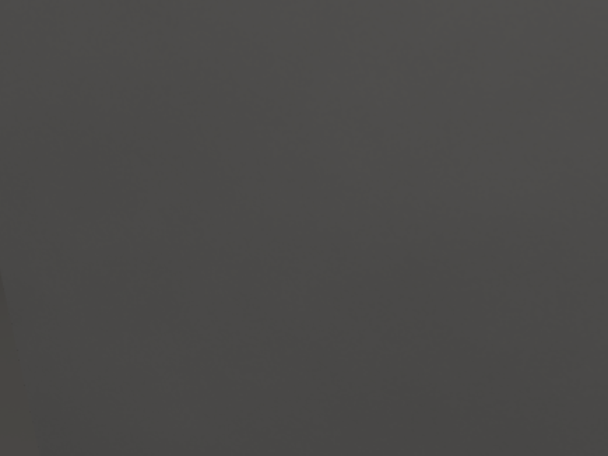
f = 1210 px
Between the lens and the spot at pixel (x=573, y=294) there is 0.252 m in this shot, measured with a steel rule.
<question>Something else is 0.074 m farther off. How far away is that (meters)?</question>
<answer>0.326 m</answer>
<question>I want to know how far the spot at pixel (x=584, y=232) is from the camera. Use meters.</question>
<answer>0.244 m</answer>
